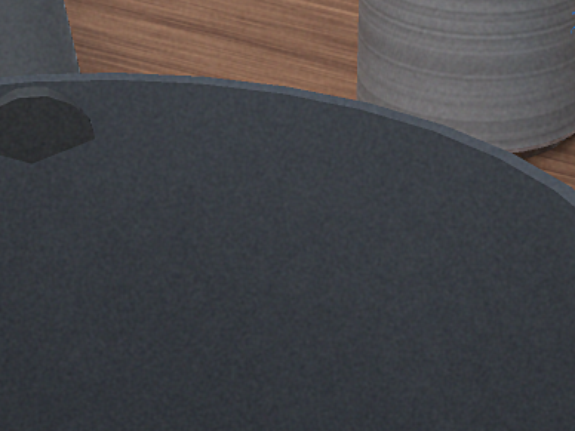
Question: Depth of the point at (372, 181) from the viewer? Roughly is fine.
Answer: 24 inches

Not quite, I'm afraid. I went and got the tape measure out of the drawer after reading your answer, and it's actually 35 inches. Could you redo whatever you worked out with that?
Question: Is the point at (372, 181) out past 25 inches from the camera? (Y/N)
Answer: Y

